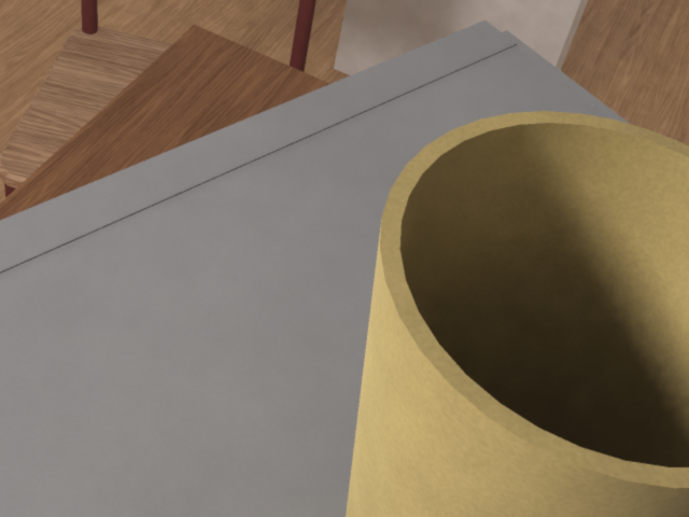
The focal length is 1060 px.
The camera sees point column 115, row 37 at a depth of 75.4 in.
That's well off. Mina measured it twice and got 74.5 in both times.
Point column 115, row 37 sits 74.5 in from the camera.
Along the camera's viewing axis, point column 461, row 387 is 5.4 in out.
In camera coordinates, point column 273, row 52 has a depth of 105.7 in.
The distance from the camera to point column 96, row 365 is 9.9 in.
